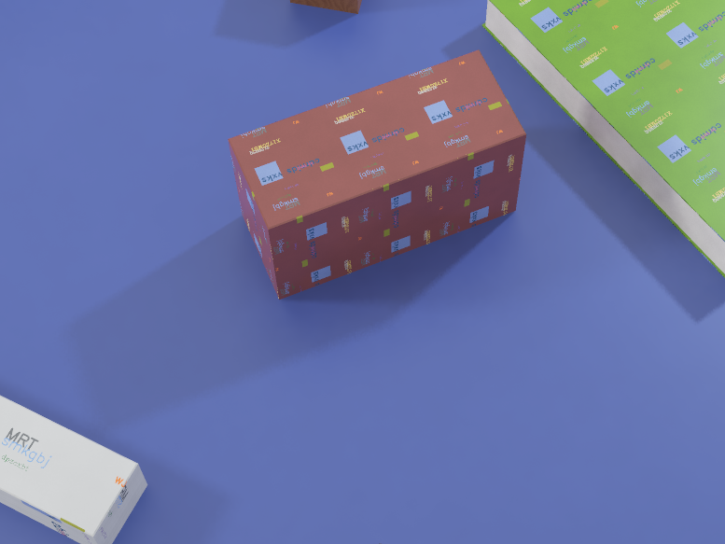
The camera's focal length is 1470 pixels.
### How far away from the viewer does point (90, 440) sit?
about 837 mm

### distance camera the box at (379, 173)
about 854 mm

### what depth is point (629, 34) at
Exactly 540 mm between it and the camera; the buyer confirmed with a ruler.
540 mm

